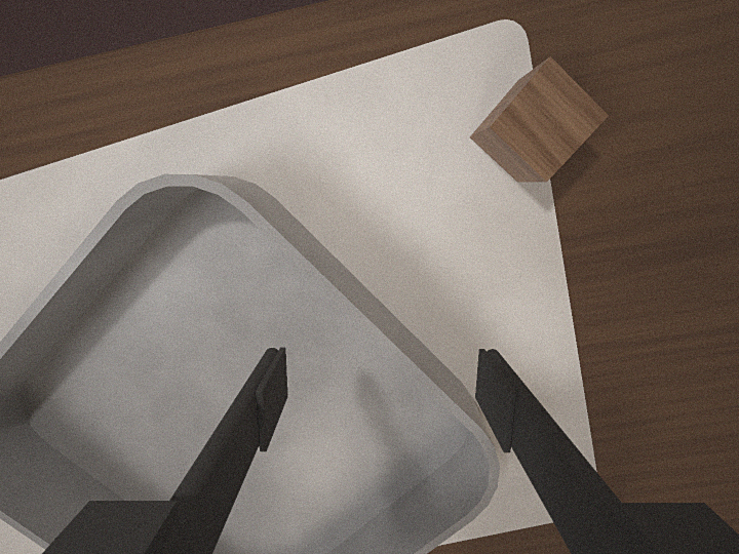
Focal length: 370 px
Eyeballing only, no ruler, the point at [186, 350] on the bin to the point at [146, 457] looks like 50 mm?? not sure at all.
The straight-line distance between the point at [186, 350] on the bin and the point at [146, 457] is 95 mm.
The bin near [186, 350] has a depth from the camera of 250 mm.
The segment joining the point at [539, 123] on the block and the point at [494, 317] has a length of 120 mm.
